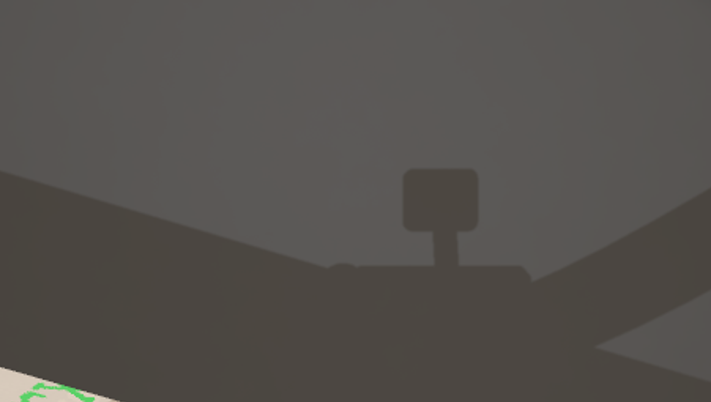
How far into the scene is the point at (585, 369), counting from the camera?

906 mm

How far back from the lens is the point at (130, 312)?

915 mm

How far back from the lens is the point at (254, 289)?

909 mm

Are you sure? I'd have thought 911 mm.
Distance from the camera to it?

909 mm

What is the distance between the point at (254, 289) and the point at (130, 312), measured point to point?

146 mm

